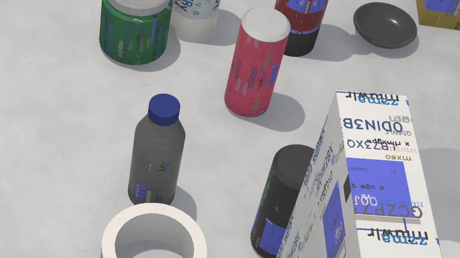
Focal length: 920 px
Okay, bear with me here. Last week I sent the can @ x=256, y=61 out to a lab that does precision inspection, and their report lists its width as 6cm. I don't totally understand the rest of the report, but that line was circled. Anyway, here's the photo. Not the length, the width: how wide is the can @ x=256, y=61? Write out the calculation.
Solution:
True size = 6.0 cm (given)
There's nothing to calculate: the width is 6.0 cm.
